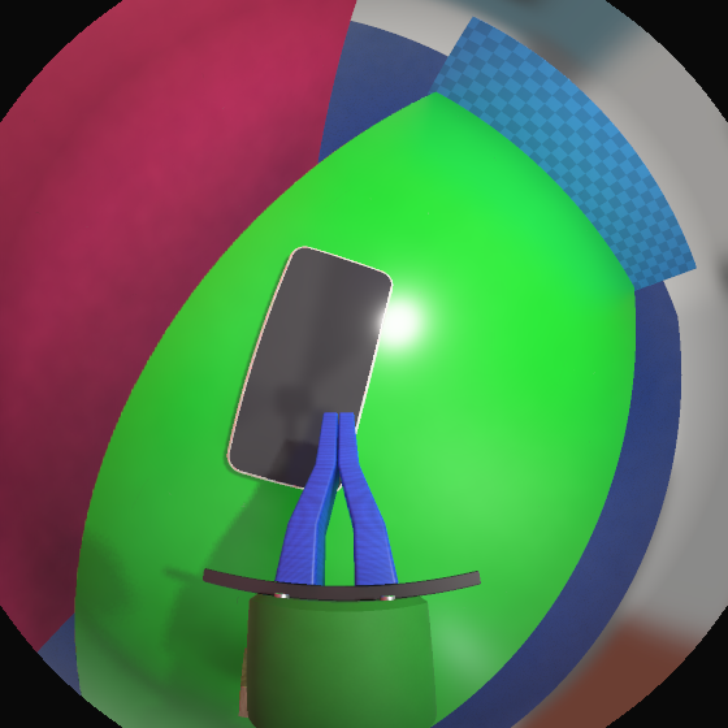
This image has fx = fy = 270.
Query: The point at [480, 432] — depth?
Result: 201mm
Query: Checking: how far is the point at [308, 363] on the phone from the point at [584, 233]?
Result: 474mm
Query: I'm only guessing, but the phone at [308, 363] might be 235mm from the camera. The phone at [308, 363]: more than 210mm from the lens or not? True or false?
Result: false
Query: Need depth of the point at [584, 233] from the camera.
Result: 307mm
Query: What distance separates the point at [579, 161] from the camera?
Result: 250mm
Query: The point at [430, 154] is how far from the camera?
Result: 236mm
